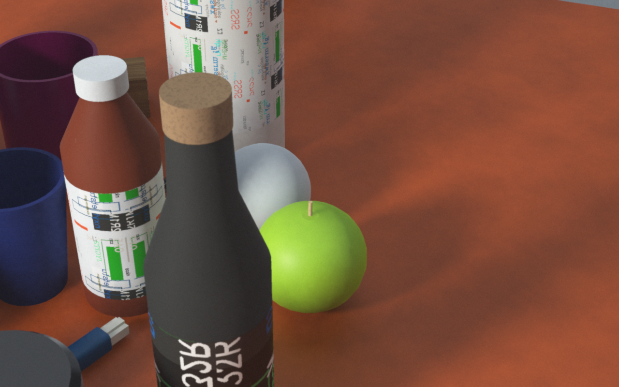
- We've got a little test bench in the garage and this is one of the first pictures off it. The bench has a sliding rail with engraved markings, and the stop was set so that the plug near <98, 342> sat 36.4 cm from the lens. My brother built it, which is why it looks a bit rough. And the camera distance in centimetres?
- 36.4 centimeters
